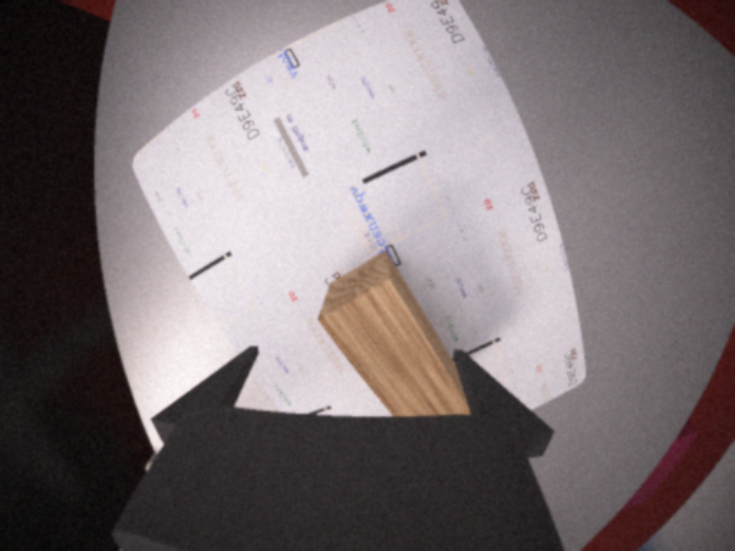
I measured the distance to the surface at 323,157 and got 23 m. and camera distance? That 23 m doesn't fit this picture. I'd estimate 22.9 centimetres.
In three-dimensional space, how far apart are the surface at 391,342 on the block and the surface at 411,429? Somewhere around 11.7 centimetres.
